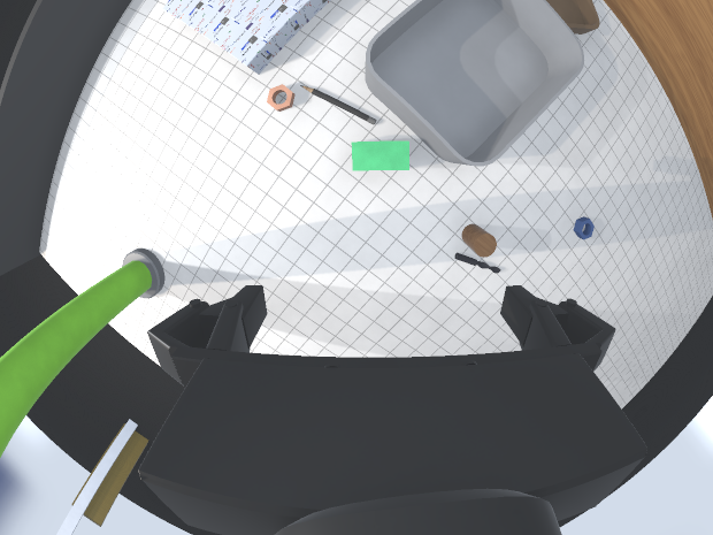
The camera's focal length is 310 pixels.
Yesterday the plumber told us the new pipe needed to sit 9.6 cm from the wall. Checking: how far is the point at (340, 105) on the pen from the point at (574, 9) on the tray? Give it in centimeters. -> 43.8 cm
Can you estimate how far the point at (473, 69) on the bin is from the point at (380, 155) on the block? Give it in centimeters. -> 19.1 cm
